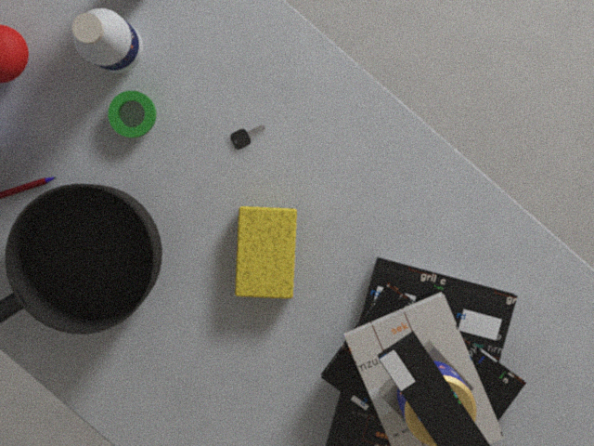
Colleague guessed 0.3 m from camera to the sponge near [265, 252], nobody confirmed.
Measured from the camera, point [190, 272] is 1.58 m away.
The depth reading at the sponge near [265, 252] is 1.54 m.
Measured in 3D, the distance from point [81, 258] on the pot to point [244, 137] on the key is 0.24 m.
